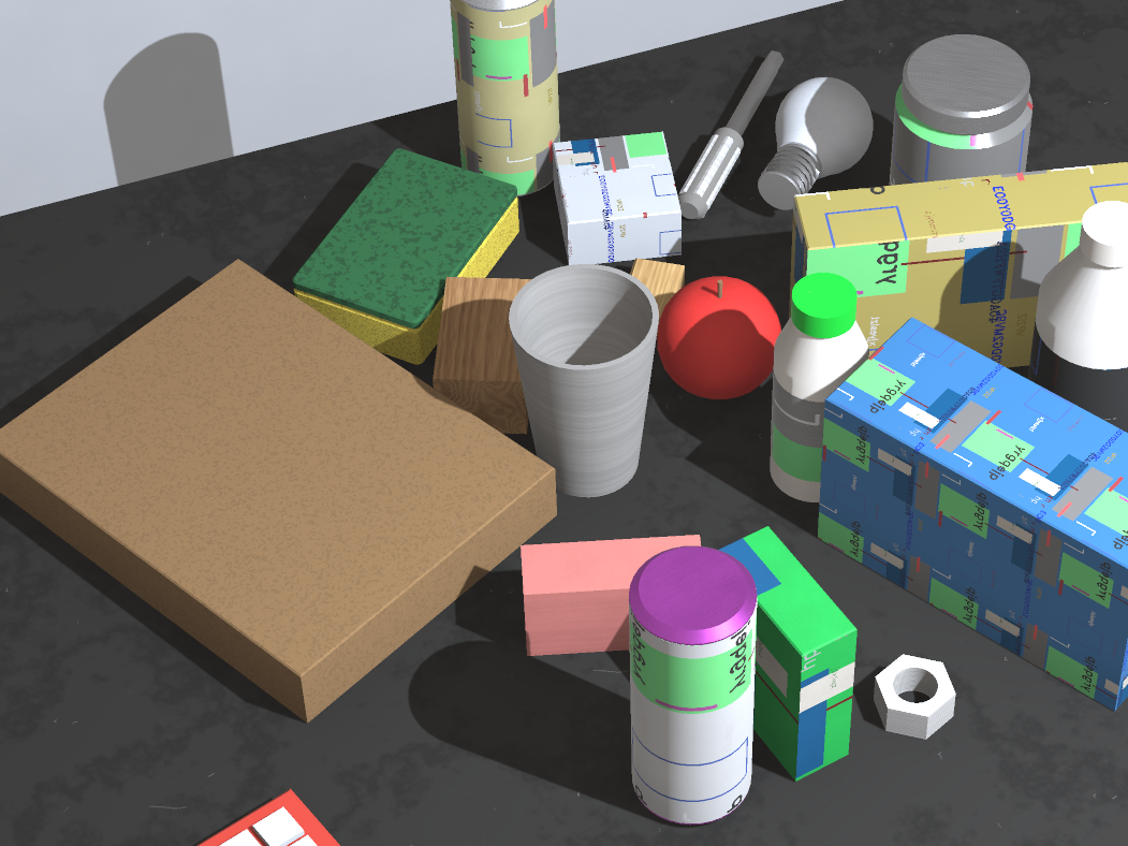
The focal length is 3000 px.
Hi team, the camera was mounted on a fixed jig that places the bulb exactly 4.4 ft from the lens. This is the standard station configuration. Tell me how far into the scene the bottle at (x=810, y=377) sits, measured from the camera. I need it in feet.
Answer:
3.9
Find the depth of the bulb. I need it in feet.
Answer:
4.4
